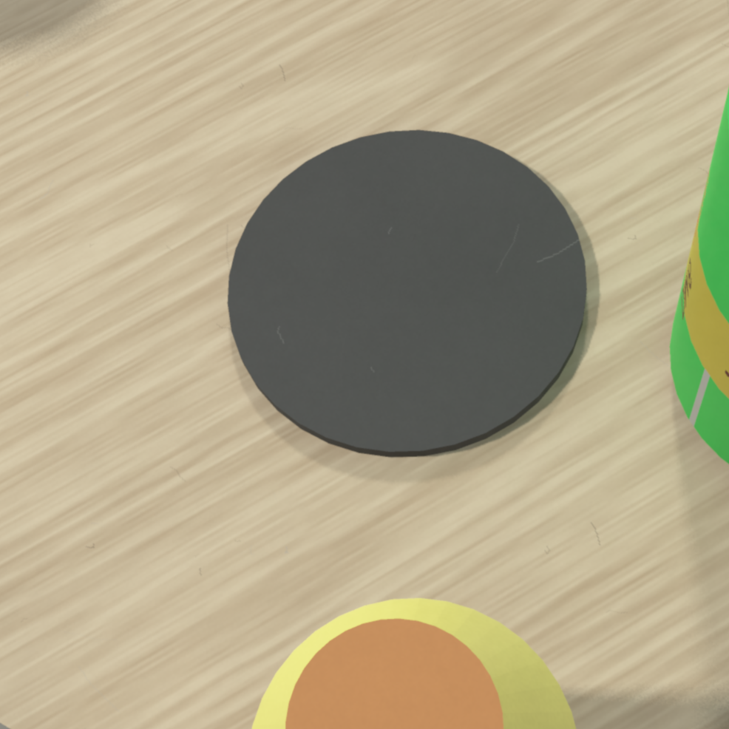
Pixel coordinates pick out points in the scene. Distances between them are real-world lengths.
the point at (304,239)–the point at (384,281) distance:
2.4cm.
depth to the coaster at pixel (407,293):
34.2cm.
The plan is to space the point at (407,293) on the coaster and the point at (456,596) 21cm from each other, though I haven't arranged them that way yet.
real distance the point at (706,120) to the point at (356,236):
9.6cm.
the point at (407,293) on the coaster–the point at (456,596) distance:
7.6cm.
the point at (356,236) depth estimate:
35cm.
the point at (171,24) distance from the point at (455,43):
8.1cm.
